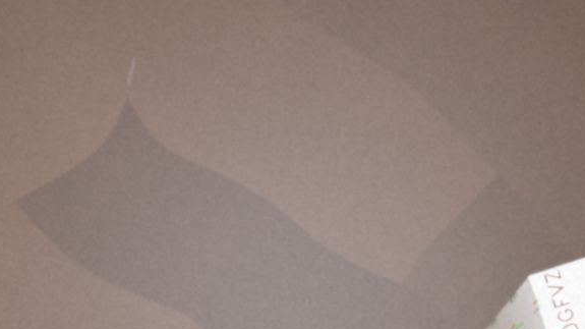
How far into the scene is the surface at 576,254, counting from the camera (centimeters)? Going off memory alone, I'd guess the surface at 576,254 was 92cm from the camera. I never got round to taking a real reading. Roughly 89.9cm.
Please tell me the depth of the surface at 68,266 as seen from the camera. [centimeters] Roughly 89.9cm.
